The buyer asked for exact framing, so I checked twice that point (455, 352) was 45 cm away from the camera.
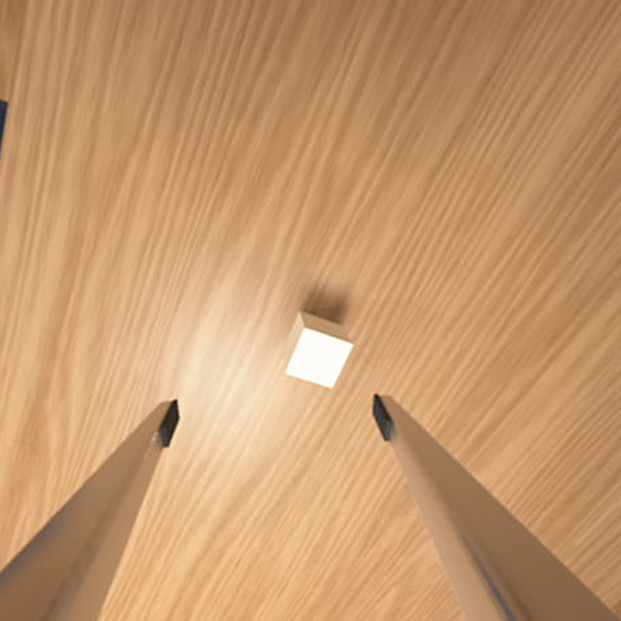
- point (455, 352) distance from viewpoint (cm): 45
